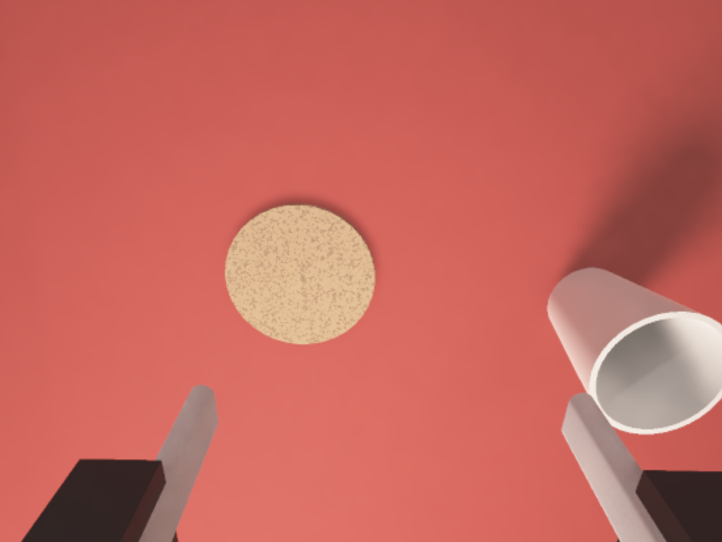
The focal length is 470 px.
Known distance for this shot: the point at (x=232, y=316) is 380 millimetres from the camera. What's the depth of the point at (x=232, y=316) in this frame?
380 millimetres
